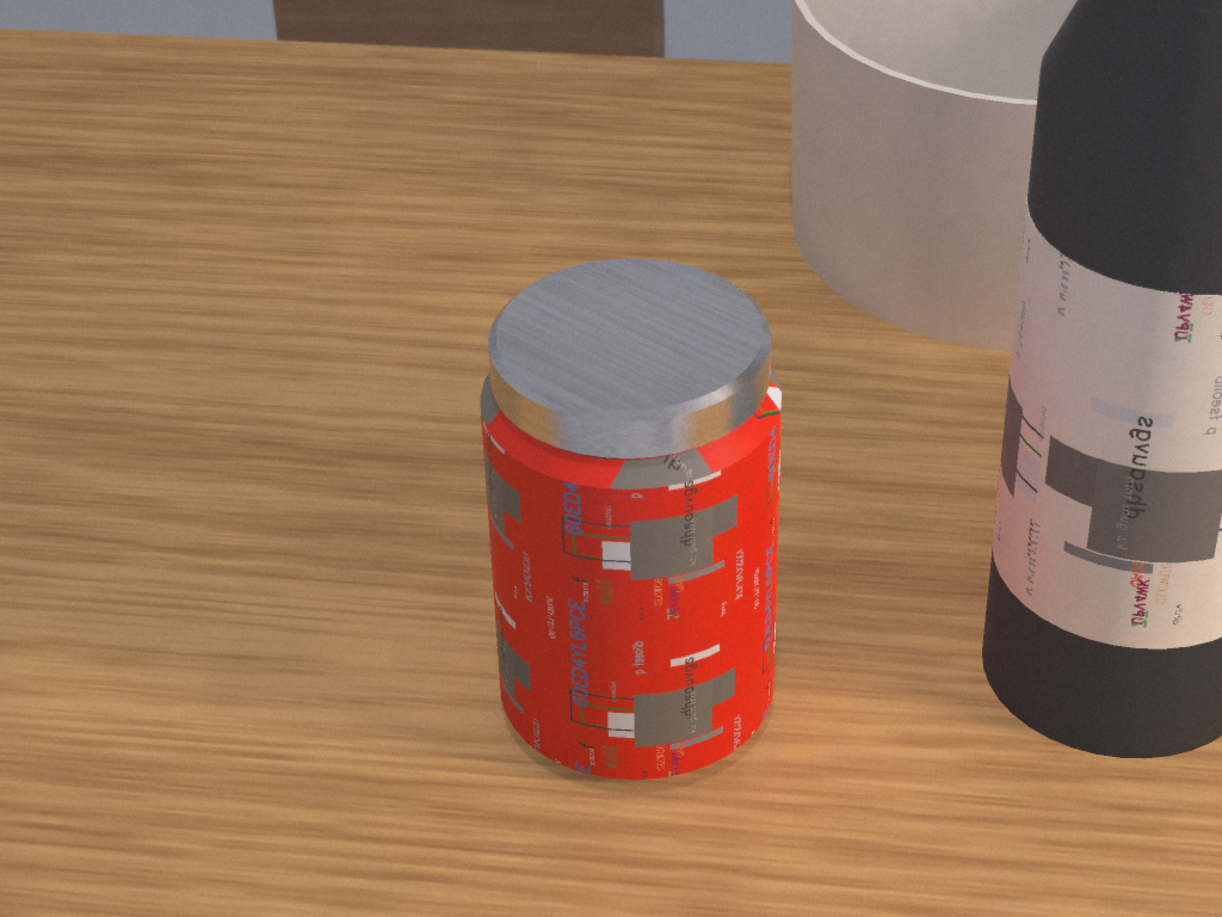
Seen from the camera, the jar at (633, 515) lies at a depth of 564 millimetres.
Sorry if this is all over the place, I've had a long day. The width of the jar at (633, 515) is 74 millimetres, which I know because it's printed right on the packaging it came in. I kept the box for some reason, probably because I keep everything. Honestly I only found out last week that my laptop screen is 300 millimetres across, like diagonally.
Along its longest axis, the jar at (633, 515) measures 138 millimetres.
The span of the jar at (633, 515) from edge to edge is 74 millimetres.
